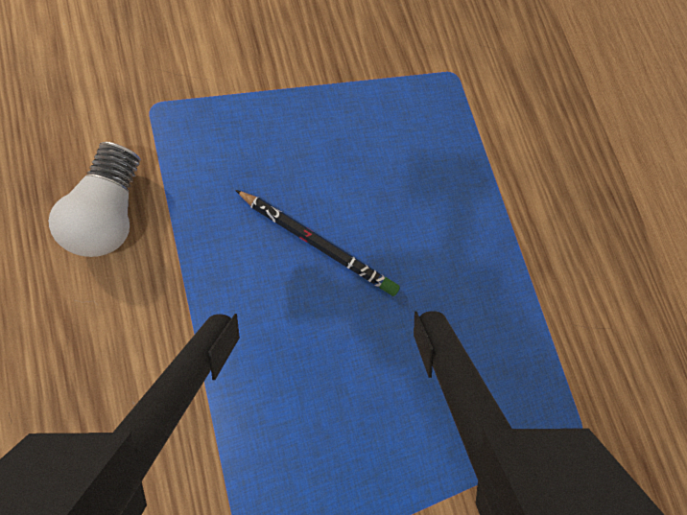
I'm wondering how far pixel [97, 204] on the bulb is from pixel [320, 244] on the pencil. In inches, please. That's roughly 5.7 inches.
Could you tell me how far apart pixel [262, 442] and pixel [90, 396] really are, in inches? Around 4.5 inches.
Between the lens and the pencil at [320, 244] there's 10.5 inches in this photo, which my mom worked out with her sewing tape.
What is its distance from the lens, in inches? The camera is 10.5 inches from the pencil at [320, 244].
